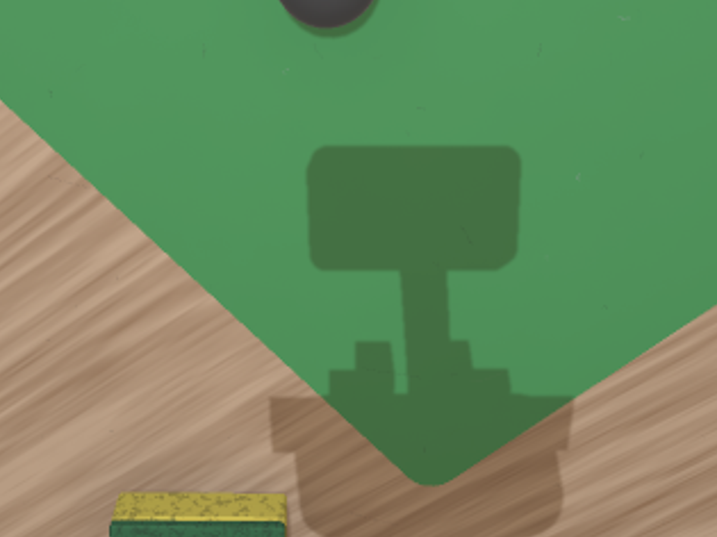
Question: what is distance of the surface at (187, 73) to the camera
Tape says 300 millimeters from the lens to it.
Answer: 300 millimeters

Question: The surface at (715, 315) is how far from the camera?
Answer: around 345 millimeters

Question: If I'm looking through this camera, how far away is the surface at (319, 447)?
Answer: around 366 millimeters

